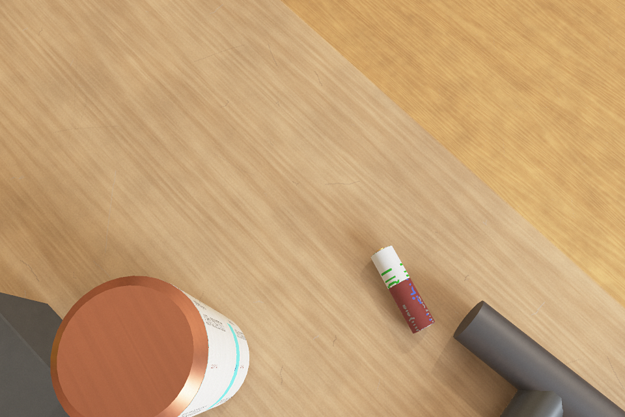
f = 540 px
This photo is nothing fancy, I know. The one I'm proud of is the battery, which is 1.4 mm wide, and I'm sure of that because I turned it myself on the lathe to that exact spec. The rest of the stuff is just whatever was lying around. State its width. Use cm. That 1.4 mm doesn't fit this picture. I'd estimate 1.4 cm.
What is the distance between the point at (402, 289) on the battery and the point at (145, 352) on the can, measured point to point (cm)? approximately 16.5 cm
